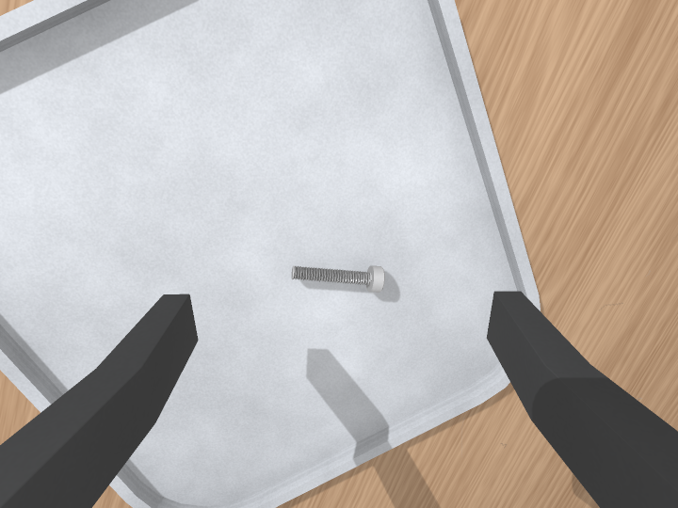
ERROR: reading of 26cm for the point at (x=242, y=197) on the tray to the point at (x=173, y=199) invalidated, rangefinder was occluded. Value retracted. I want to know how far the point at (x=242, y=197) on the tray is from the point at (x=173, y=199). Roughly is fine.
2cm.

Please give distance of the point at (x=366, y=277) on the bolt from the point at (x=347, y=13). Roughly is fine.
8cm.

